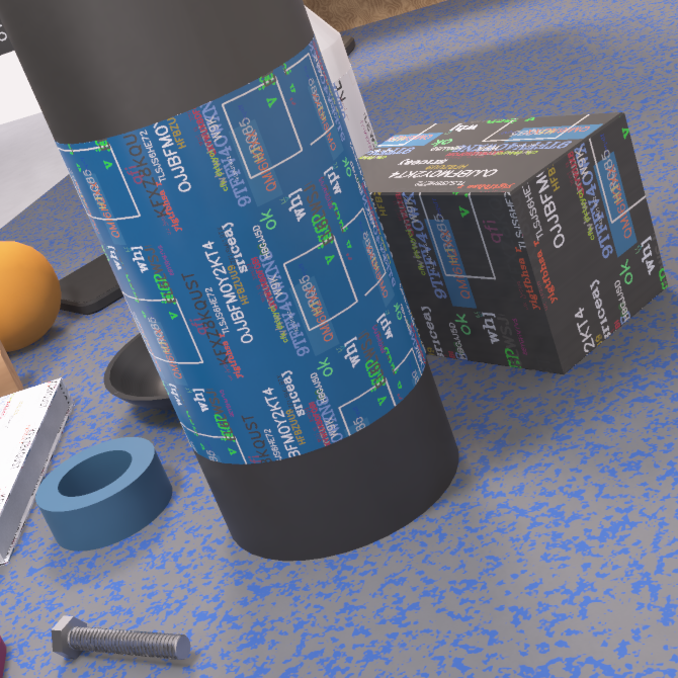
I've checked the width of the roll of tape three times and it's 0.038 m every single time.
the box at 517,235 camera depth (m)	0.342
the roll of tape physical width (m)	0.038
